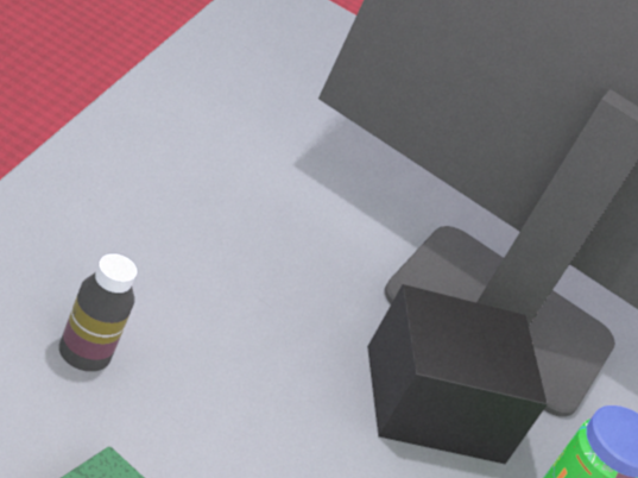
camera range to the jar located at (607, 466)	111.3 cm.
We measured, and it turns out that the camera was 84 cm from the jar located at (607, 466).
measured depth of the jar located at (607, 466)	84 cm.
